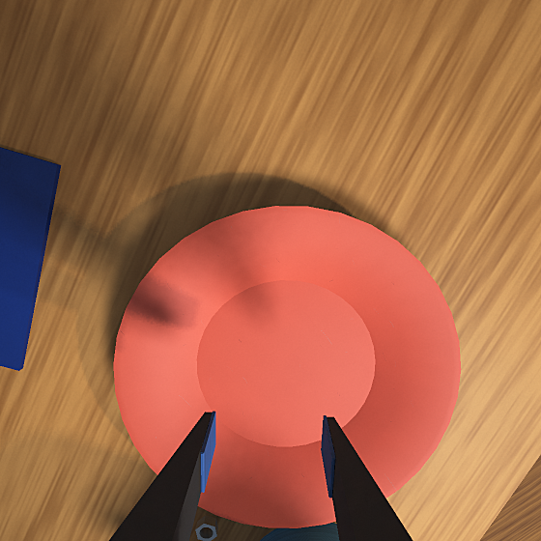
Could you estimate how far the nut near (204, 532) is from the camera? 185 millimetres.
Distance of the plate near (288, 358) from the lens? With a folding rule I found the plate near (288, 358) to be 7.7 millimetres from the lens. I think there's been a mix-up: it looks like 166 millimetres, not 7.7 millimetres.
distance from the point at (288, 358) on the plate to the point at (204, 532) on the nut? 101 millimetres.
